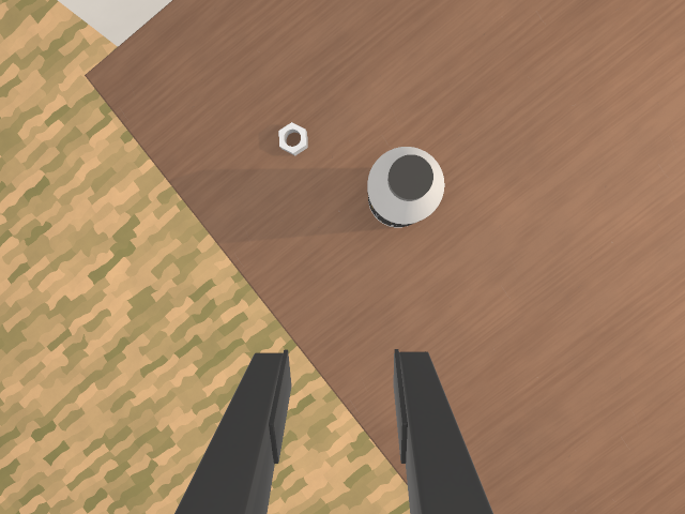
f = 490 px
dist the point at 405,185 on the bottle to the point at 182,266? About 93.5 cm.
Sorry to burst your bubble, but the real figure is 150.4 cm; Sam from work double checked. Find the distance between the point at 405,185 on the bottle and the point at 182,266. 150.4 cm.
